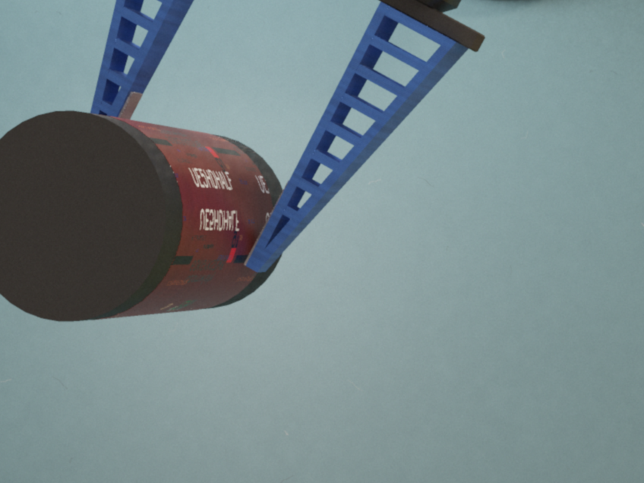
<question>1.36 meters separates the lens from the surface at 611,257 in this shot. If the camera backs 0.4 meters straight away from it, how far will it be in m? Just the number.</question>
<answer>1.76</answer>
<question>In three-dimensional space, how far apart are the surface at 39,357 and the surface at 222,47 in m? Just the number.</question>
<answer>0.303</answer>
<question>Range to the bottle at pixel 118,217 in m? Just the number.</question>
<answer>0.776</answer>
